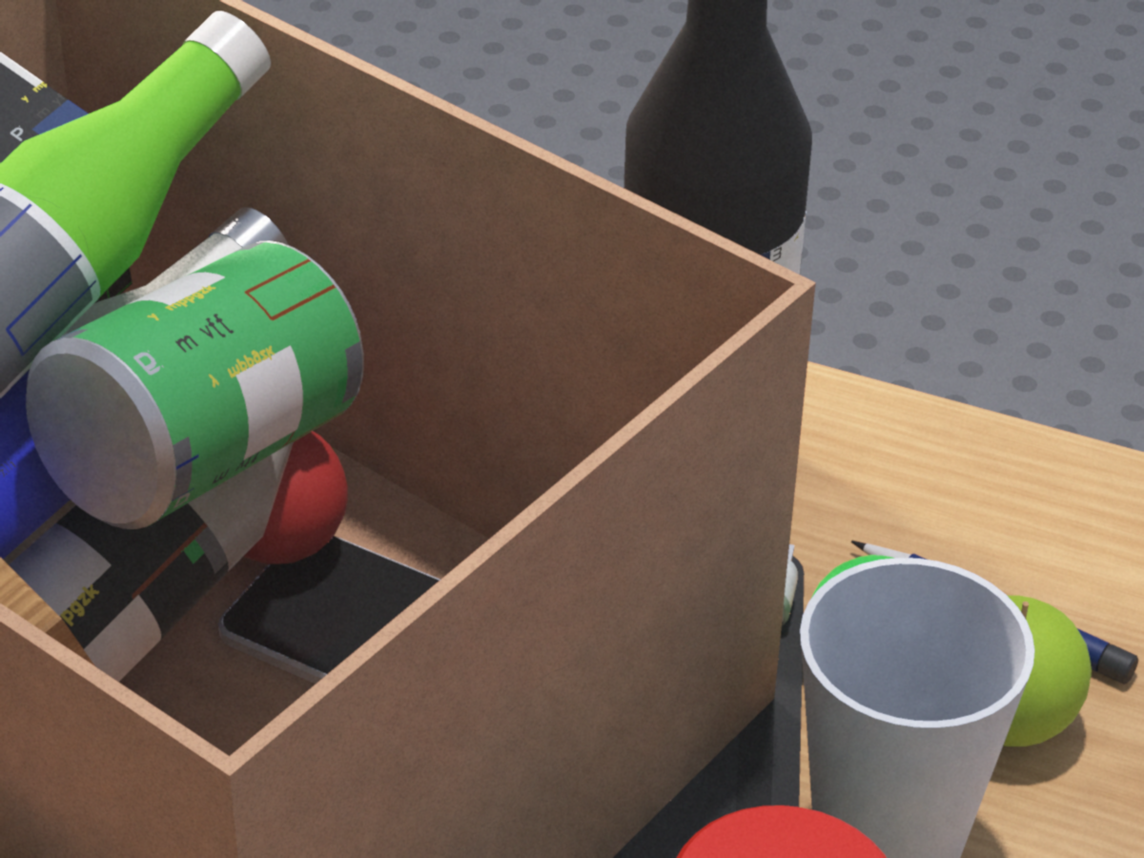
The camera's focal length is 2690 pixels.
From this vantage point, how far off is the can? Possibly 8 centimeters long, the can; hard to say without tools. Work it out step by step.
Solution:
Actual size ~ 12.6 cm
Endpoints: (45, 465), (342, 293)
Size in the image = sqrt((342 - 45)**2 + (465 - 293)**2) = 343 px
Depth = focal length * actual size / size in the image = 2690 * 12.6 / 343 = 98.8 cm
